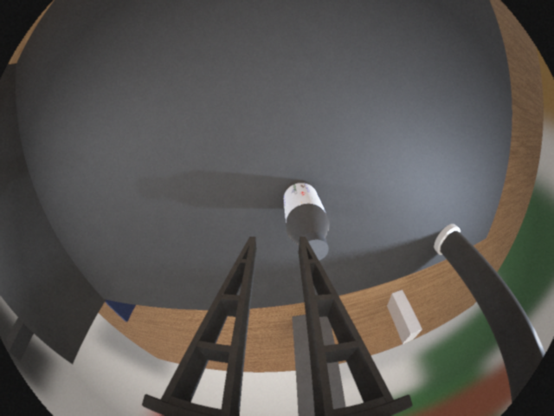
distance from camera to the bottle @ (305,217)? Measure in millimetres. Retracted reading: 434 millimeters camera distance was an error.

205

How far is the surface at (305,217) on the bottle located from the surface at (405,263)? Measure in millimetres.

384

